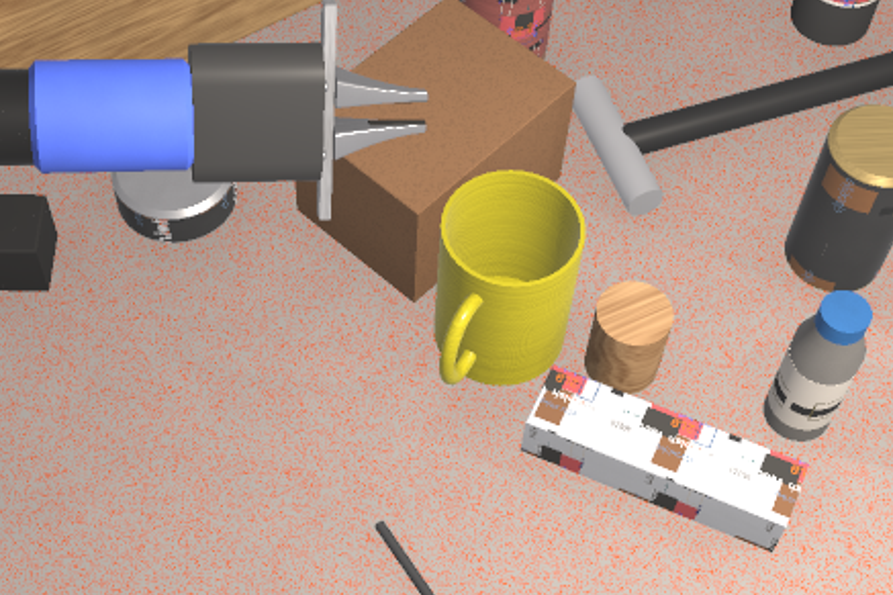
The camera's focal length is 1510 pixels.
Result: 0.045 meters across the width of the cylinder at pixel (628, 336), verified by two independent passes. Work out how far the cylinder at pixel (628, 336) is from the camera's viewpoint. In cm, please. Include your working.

True size ≈ 4.5 cm (as stated)
Opposite edges: (593, 323), (662, 347)
Apparent size = √((662 − 593)² + (347 − 323)²) = 73 px
Depth = focal length × true size ÷ apparent size = 1510 × 4.5 ÷ 73 = 93.1 cm
